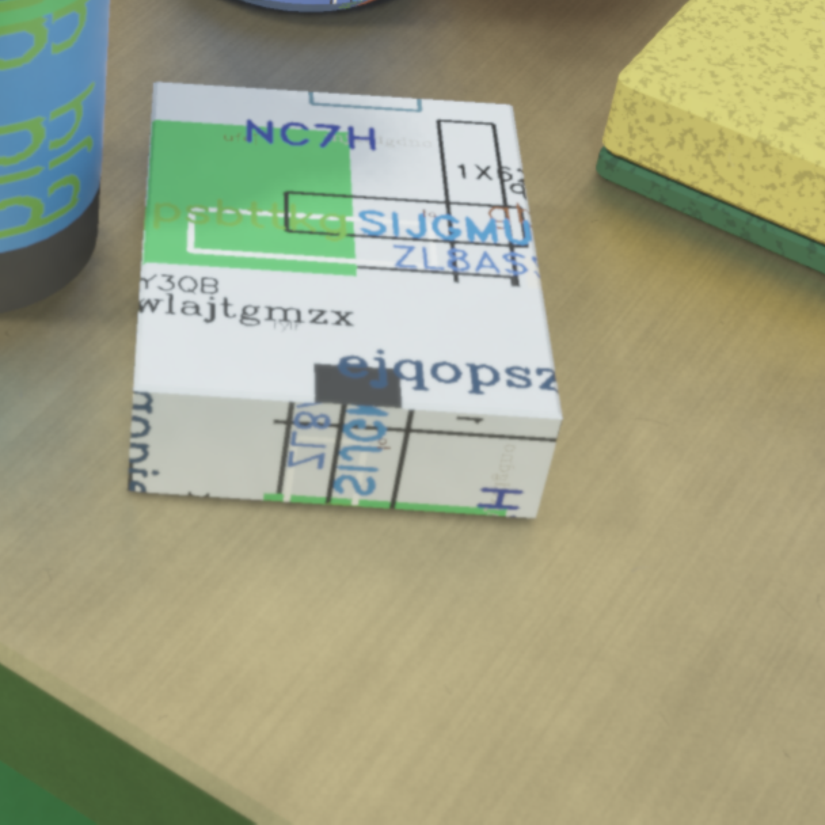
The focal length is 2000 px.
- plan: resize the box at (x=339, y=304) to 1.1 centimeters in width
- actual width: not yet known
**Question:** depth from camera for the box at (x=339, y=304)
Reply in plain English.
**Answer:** It's roughly 33.8 centimeters from the lens.

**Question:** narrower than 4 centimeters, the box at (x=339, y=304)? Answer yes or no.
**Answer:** no

